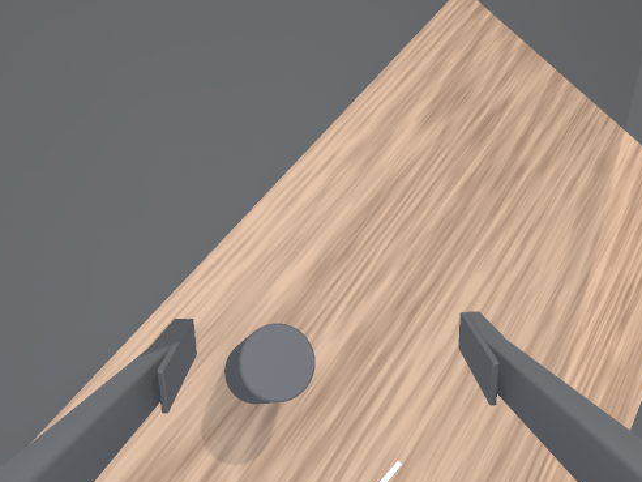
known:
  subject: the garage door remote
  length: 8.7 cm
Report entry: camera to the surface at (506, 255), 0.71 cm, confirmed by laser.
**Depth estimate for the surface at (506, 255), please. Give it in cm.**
0.71 cm can't be right. It looks like about 38.5 cm.

